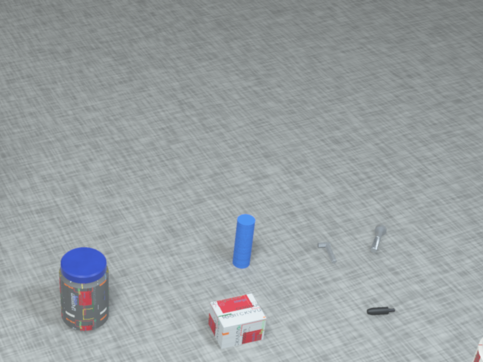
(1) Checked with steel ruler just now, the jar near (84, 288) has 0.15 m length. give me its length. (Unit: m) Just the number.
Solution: 0.15
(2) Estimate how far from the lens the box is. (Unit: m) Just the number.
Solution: 1.54
